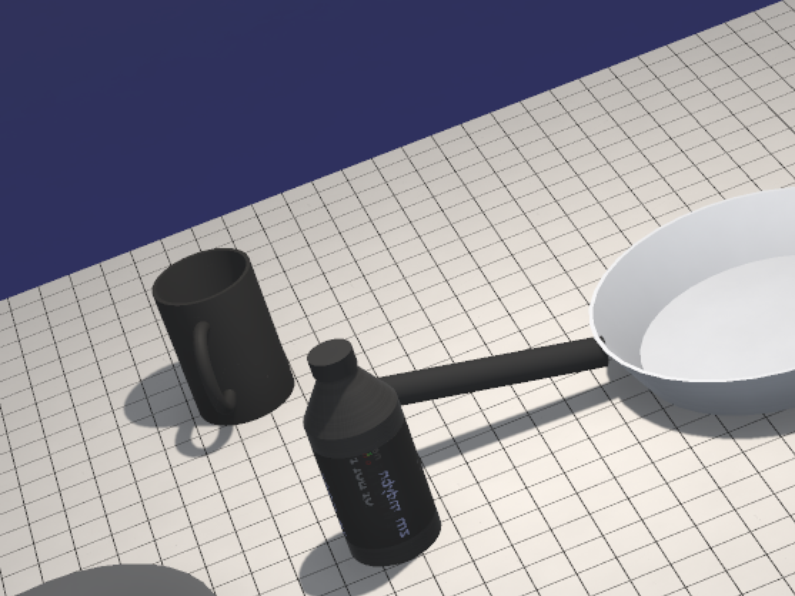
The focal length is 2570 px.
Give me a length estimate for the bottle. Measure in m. 0.16 m
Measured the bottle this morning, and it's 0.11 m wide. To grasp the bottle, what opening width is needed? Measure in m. 0.11 m
